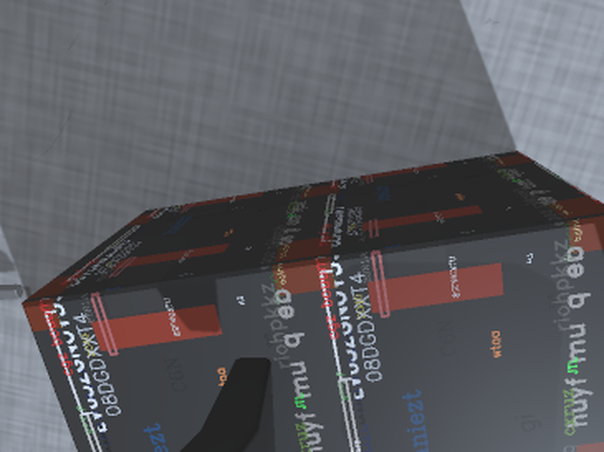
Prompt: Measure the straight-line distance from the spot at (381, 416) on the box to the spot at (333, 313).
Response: 2.4 centimetres

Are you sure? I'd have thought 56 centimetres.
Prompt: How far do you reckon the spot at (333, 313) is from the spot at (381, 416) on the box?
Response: 2.4 centimetres

